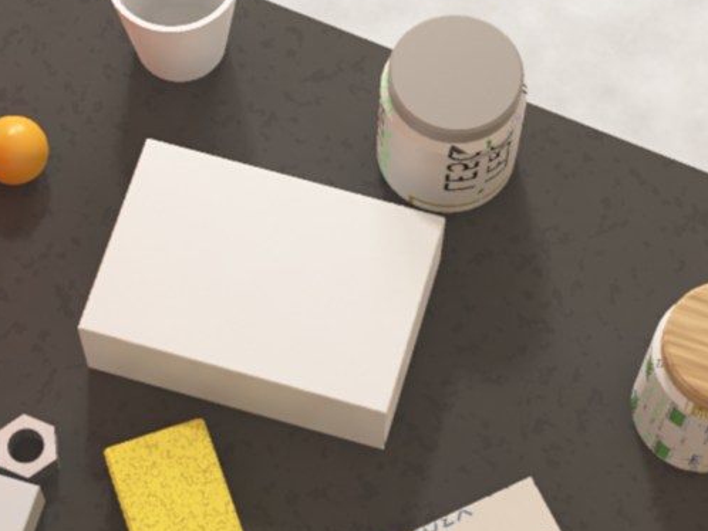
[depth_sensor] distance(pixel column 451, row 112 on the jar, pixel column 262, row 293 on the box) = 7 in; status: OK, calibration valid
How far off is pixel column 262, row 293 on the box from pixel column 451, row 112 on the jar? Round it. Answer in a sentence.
You said it's 7 in.

